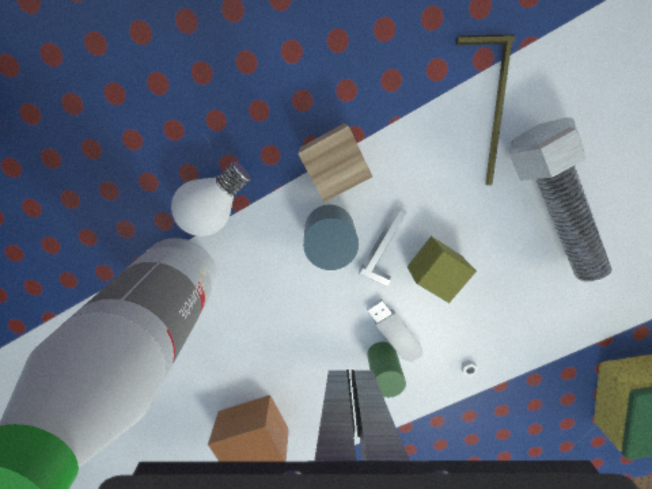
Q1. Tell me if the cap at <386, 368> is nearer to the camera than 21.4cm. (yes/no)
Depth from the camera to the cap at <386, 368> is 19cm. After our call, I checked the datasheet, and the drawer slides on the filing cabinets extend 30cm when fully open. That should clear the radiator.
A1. Yes

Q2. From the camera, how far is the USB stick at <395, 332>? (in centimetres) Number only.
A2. 20.3

